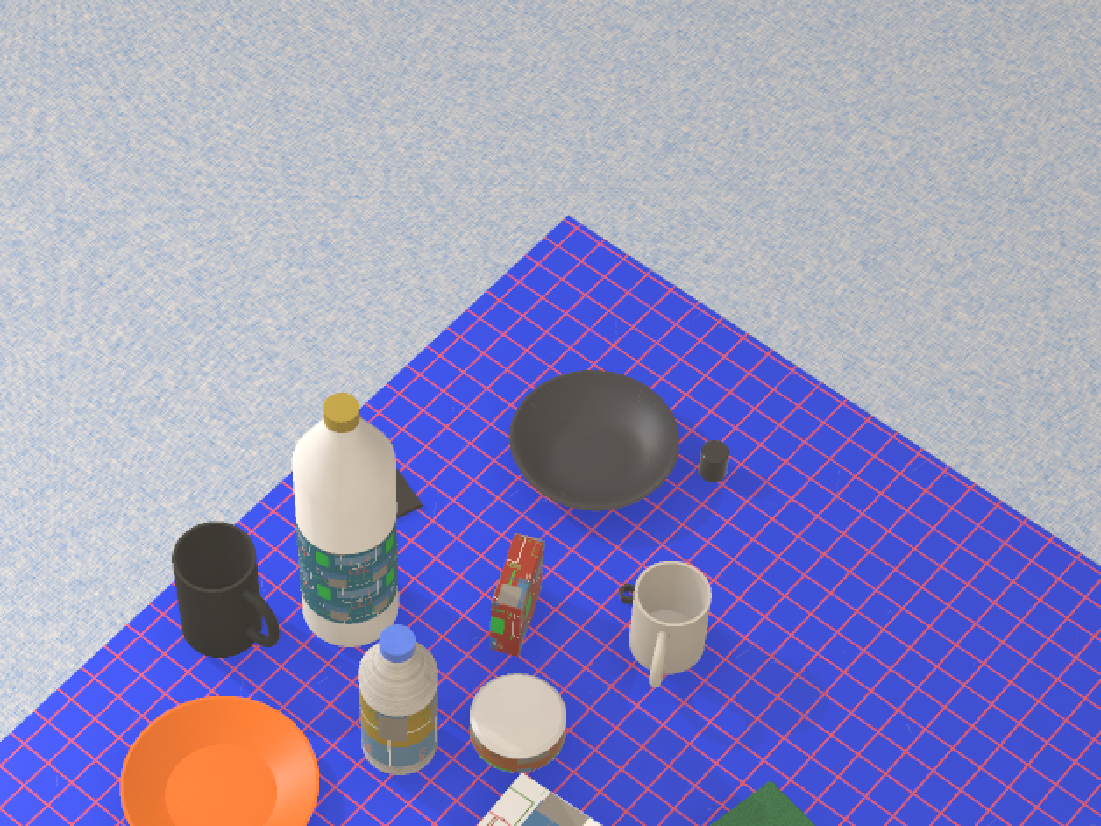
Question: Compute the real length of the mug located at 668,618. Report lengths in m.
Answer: 0.1 m

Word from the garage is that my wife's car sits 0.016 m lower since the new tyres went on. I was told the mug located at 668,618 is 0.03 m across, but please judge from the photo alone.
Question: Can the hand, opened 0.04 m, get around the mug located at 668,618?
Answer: No

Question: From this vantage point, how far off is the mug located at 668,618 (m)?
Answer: 2.67 m

